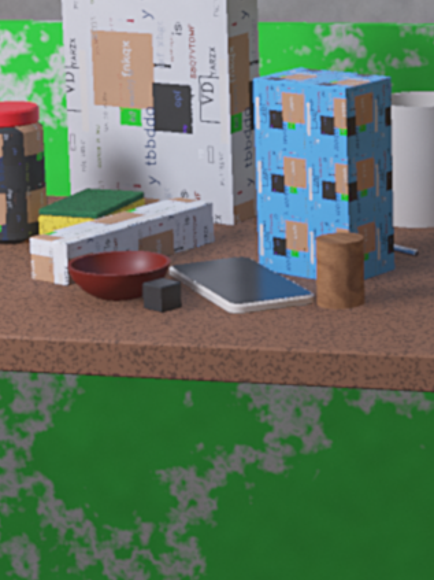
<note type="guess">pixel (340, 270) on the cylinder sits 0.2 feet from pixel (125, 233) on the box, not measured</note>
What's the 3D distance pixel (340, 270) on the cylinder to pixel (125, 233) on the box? Around 0.8 feet
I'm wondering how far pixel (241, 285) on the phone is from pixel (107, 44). Around 1.3 feet
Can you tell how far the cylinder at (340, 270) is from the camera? Around 6.8 feet
